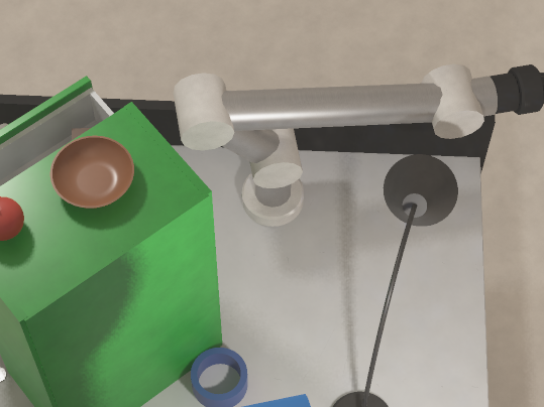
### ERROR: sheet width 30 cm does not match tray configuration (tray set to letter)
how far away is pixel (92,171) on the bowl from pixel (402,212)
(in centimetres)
It comes to 53 cm.

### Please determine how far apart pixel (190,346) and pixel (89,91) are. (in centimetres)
Somewhere around 51 cm.

